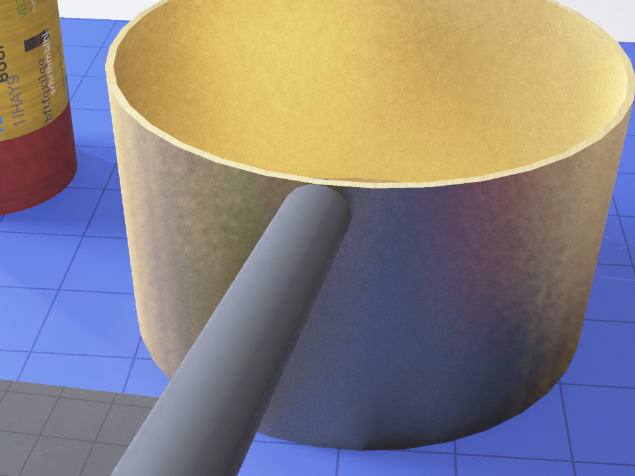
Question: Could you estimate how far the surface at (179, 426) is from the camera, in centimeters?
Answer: Approximately 21.2 cm

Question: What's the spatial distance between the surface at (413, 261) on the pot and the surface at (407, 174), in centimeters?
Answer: Approximately 20.4 cm

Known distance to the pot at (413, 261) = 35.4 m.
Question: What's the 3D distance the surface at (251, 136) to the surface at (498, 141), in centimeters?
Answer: Approximately 11.9 cm

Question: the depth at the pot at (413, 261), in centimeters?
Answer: Roughly 35.4 cm. The 35.4 m figure must have the wrong number or unit.

